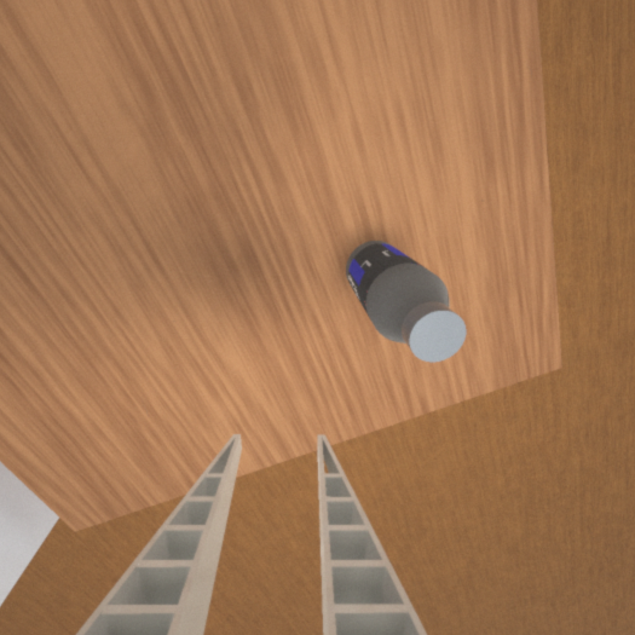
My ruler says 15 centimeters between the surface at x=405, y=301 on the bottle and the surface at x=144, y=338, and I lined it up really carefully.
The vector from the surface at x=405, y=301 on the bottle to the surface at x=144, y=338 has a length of 15 centimeters.
